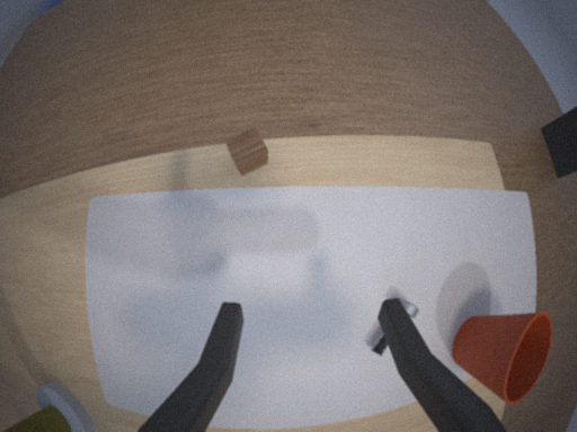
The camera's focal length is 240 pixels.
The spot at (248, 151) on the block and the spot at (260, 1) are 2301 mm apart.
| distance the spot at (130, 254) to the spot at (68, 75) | 2596 mm |
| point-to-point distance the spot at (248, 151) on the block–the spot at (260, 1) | 2301 mm |
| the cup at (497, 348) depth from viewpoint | 126 mm |
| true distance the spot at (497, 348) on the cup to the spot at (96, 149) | 1864 mm |
